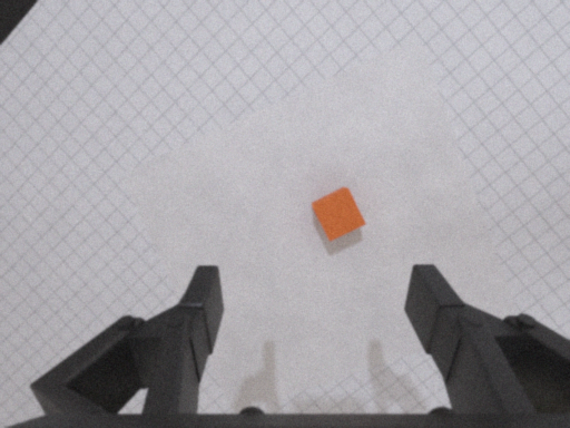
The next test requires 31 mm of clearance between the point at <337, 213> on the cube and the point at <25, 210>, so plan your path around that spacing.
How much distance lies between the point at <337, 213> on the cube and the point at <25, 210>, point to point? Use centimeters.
around 31.3 centimeters

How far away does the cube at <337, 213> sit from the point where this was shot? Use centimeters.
around 24.6 centimeters

